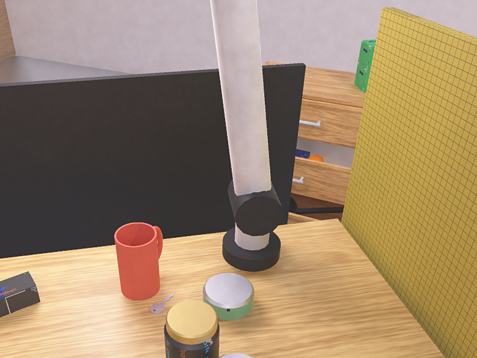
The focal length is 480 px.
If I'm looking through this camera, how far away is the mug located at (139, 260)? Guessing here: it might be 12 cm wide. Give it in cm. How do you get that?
Real span ≈ 6.8 cm
Edge pixels: (117, 264), (158, 258)
Span in pixels = sqrt((158 - 117)^2 + (264 - 258)^2) = 41 px
Depth = focal length * real span / span in pixels = 480 * 6.8 / 41 = 79.6 cm
